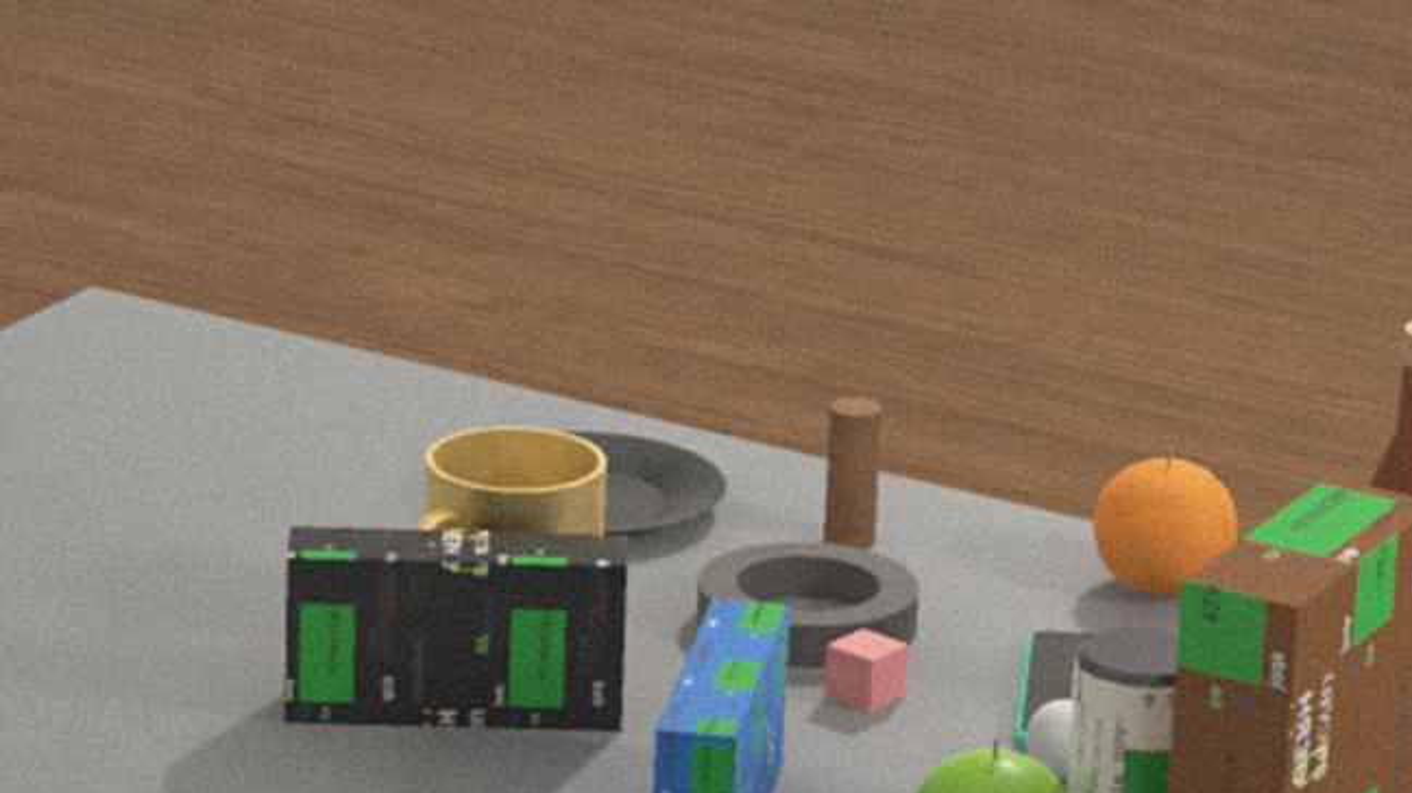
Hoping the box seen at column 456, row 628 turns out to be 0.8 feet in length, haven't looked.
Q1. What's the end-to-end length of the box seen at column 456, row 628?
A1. Roughly 0.6 feet at its longest.

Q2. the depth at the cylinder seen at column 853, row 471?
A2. Close to 11.9 feet.

